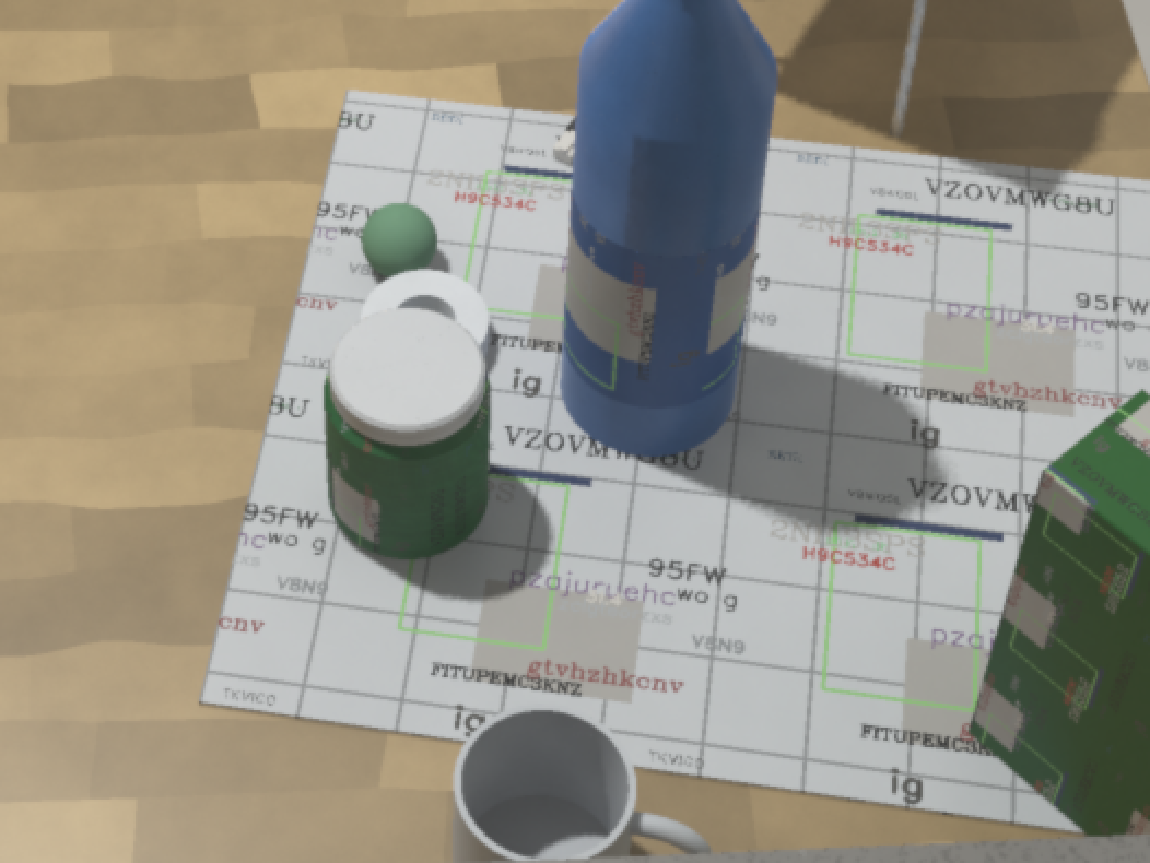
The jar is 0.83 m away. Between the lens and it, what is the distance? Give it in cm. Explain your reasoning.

Distance ≈ 83.0 cm, as given
So the depth is 83.0 cm.
